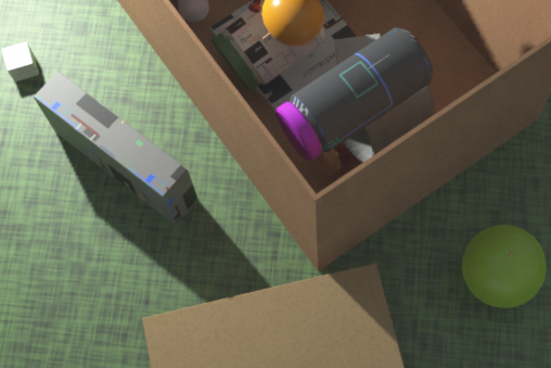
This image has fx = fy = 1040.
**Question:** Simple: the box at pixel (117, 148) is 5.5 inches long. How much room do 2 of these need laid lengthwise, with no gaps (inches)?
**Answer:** 11 inches.

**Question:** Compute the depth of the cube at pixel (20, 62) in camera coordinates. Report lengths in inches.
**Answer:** 32.2 inches.

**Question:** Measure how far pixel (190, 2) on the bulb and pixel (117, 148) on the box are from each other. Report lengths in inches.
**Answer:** 6 inches.

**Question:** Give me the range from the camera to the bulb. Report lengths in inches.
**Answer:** 32.7 inches.

